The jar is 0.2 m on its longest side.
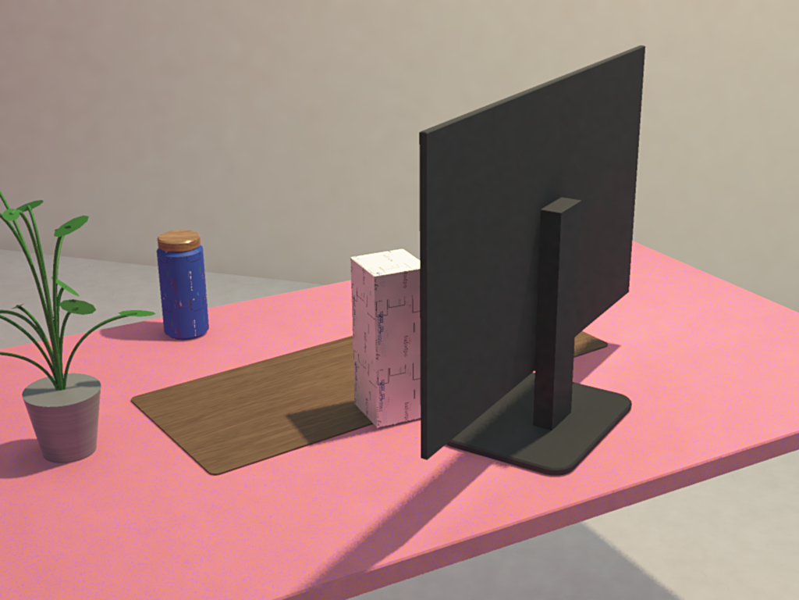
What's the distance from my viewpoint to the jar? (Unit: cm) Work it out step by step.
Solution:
Physical size = 20.0 cm (given)
Edge pixels: (178, 229), (186, 339)
Size in the image = √((186 - 178)² + (339 - 229)²) = 110 px
Focal length ≈ 1150 px
Distance from the camera = focal length × physical size / size in the image = 1150 × 20.0 / 110 = 209.1 cm
